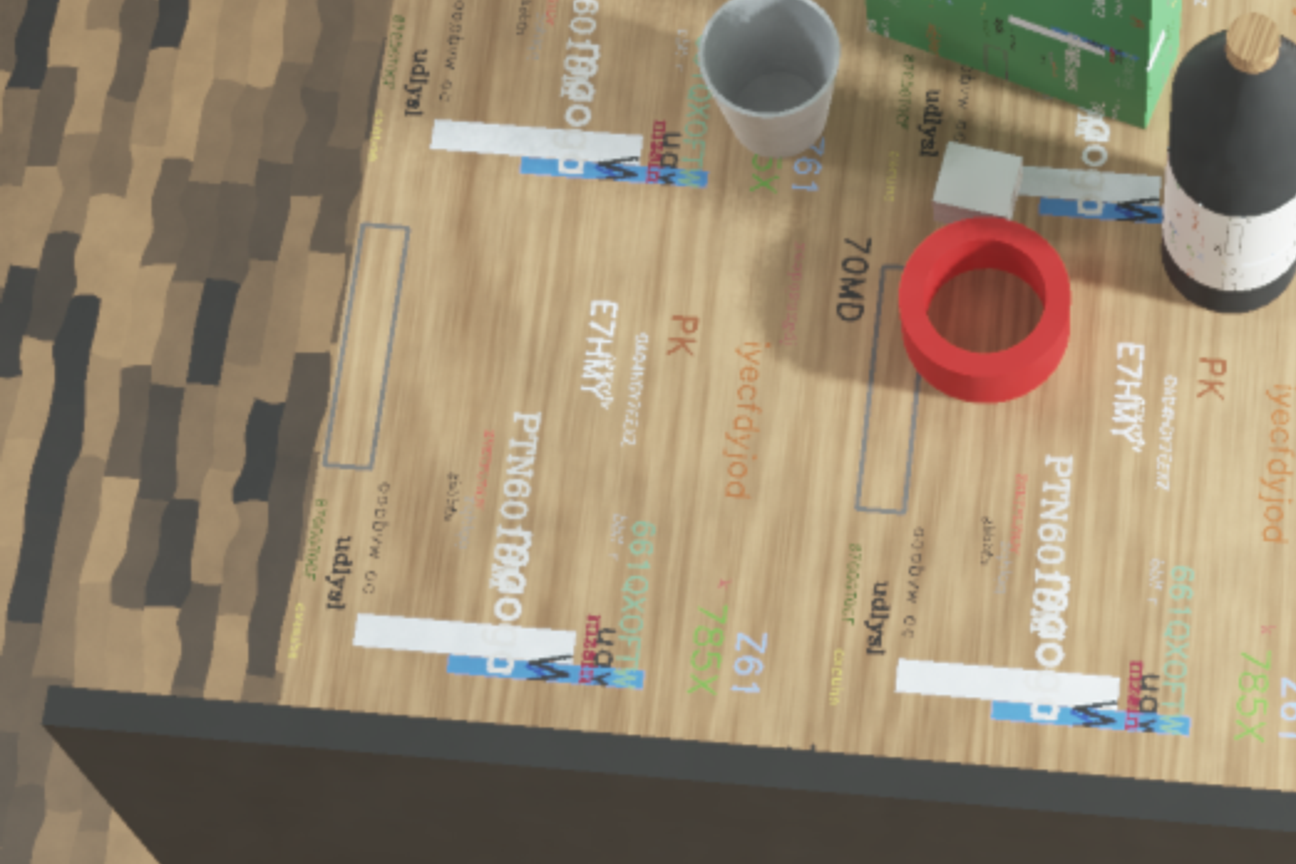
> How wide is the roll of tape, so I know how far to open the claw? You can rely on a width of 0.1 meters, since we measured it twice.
0.1 meters
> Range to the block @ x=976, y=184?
2.45 meters
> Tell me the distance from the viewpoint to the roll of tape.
2.44 meters
